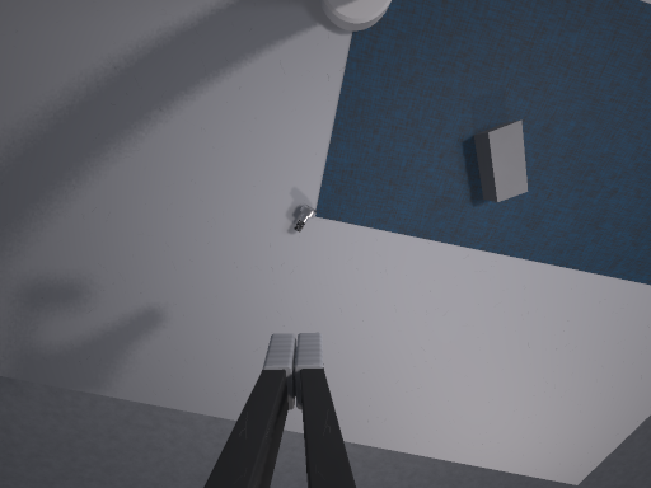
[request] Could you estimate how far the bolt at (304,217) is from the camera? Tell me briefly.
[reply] Estimated at 35 centimeters.
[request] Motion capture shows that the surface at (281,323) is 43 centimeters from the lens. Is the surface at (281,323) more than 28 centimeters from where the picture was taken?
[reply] yep
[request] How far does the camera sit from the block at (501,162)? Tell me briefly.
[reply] 32 centimeters.
